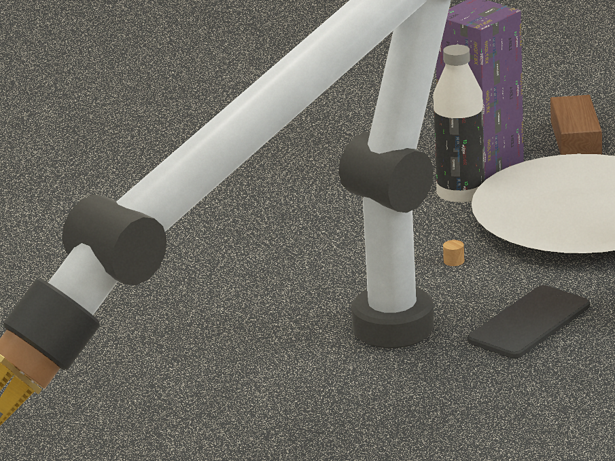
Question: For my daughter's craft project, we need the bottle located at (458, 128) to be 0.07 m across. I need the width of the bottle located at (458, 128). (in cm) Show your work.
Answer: Distance from the camera: about 311.2 cm
Edge pixels: (434, 124), (483, 122)
Size in pixels = sqrt((483 - 434)^2 + (124 - 122)^2) = 49 px
Focal length: about 2720 px
Actual size = distance from the camera * size in pixels / focal length = 311.2 * 49 / 2720 = 5.6 cm
